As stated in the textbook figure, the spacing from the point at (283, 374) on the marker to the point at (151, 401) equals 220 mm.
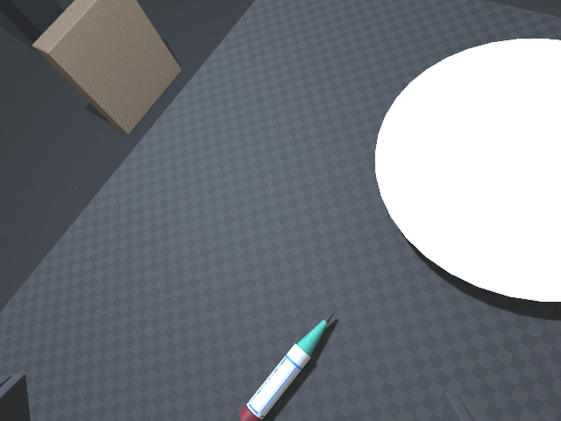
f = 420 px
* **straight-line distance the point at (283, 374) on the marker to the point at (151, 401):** 220 mm
